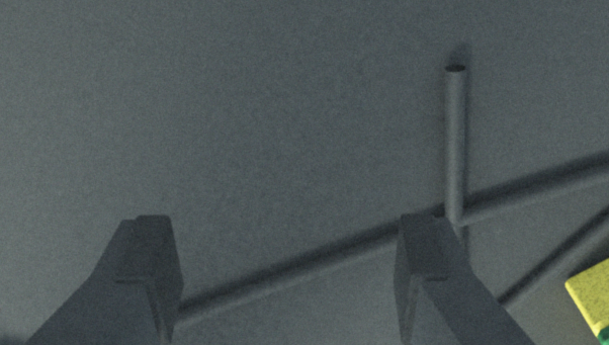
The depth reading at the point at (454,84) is 16.3 cm.
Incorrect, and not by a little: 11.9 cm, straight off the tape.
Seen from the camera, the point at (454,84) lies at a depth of 11.9 cm.
